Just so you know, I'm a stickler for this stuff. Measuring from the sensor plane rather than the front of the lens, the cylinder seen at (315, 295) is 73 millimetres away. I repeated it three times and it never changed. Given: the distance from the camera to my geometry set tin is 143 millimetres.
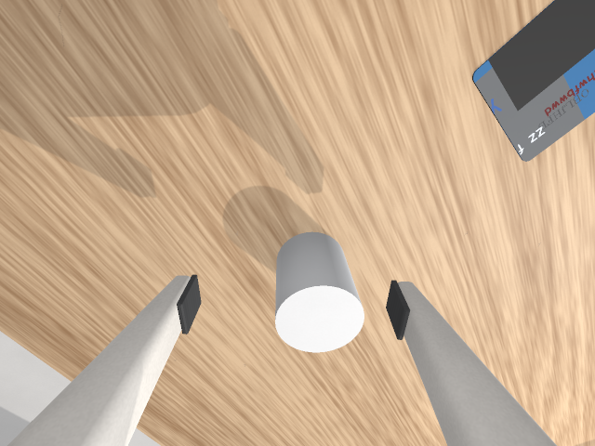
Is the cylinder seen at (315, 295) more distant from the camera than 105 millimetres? No.
